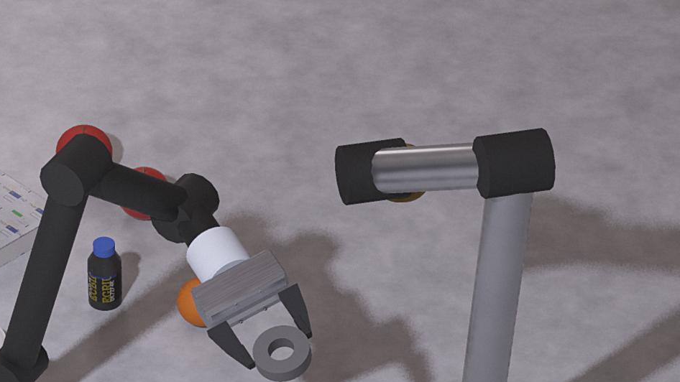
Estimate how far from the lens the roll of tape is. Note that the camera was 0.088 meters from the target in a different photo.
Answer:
roughly 3.63 meters
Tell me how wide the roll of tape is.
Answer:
roughly 0.07 meters
